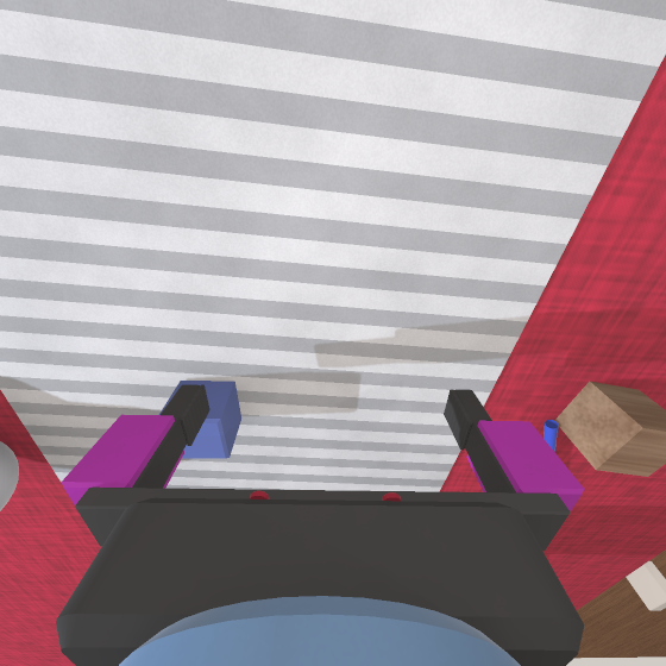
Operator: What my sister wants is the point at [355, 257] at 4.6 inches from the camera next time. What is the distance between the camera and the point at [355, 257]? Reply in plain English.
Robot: It's 4.8 inches away.
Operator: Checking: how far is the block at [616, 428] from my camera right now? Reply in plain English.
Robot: Roughly 5.7 inches.
